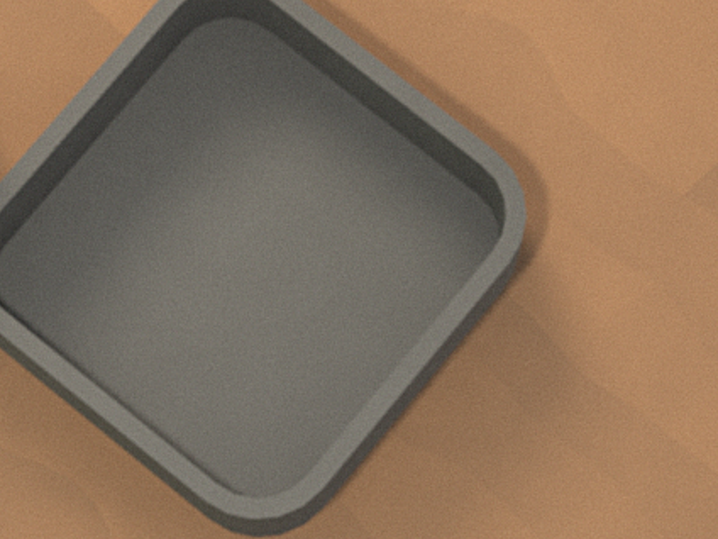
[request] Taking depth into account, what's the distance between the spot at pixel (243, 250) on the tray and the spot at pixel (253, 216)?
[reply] About 1.3 cm apart.
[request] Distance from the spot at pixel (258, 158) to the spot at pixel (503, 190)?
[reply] Around 9.9 cm.
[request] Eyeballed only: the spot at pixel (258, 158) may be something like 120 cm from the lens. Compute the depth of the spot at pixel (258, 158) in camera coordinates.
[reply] I'd say 116.1 cm.
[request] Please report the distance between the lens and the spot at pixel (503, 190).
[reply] Roughly 111.8 cm.
